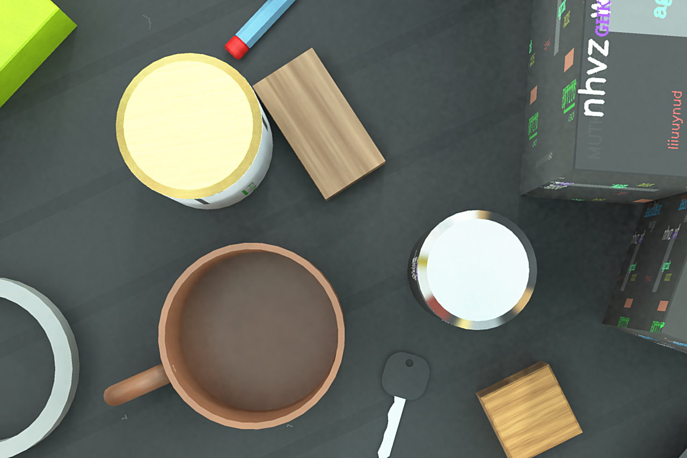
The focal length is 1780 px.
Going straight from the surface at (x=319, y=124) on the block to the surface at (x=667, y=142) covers 24.3 centimeters.
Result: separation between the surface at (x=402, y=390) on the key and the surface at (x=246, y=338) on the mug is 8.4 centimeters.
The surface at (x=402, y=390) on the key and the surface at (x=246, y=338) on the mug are 8.4 centimeters apart.
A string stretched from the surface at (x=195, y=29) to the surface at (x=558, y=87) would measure 22.8 centimeters.
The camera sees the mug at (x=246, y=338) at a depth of 90.7 centimeters.
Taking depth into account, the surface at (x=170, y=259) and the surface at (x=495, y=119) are 18.2 centimeters apart.
